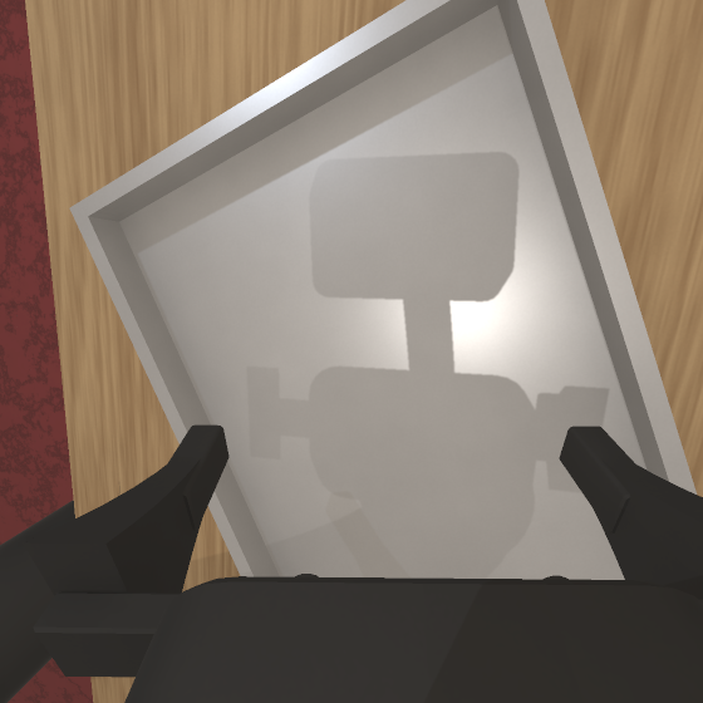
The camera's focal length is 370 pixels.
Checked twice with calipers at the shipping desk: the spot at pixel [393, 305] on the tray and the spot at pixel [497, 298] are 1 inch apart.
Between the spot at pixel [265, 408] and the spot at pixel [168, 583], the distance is 2.3 inches.
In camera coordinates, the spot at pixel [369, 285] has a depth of 3.8 inches.
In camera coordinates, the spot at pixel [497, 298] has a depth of 3.6 inches.
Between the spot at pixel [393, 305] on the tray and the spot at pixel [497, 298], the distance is 1 inch.
